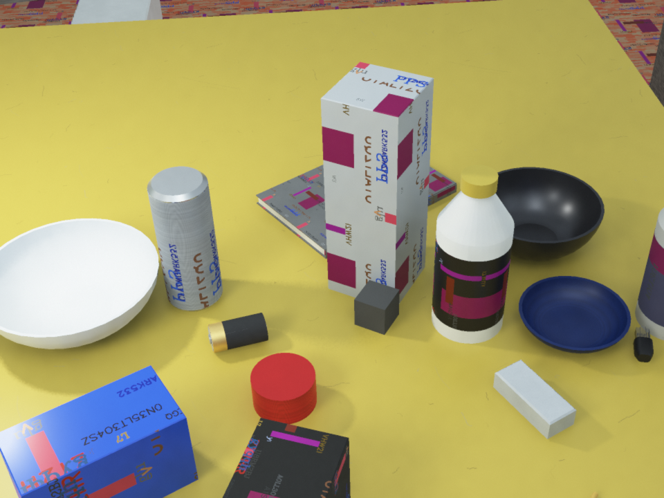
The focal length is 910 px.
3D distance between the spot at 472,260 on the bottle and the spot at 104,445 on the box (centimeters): 32.6
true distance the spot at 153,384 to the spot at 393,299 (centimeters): 24
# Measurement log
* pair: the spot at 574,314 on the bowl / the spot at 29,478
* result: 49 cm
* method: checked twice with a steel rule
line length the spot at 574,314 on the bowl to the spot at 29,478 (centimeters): 49
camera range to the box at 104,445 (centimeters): 64.3
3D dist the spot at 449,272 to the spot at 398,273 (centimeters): 6.9
